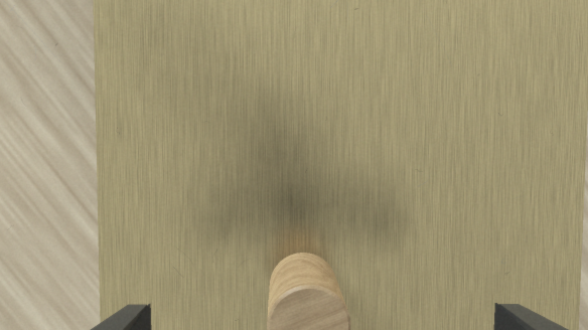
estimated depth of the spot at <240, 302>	234 mm
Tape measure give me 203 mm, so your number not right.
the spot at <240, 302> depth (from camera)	203 mm
